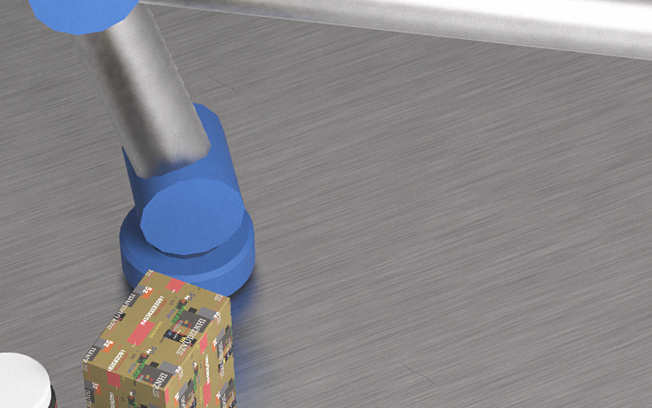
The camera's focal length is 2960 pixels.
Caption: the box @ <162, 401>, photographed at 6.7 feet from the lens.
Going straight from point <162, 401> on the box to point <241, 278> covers 1 foot.
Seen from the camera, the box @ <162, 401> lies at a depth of 6.7 feet.
